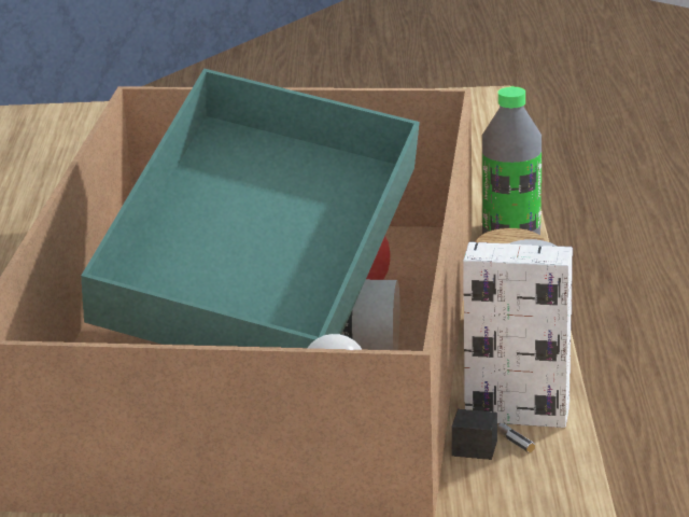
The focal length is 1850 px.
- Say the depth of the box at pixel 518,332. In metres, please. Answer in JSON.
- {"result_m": 1.7}
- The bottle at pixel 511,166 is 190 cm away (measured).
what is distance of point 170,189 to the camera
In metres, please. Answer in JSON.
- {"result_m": 1.74}
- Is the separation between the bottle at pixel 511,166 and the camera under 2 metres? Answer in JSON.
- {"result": true}
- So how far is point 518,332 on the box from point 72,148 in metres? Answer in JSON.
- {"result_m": 0.83}
